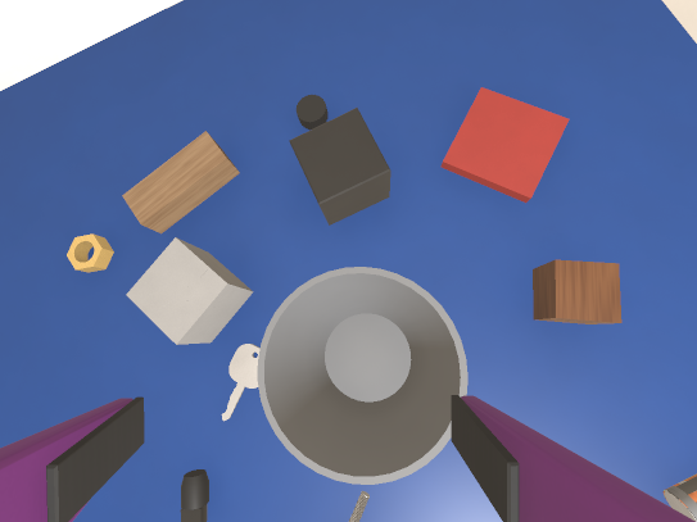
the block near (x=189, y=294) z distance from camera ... 23 centimeters
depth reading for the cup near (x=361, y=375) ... 25 centimeters
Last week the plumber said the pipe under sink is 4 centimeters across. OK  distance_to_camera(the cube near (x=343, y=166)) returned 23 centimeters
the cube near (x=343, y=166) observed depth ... 23 centimeters
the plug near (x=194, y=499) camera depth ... 23 centimeters
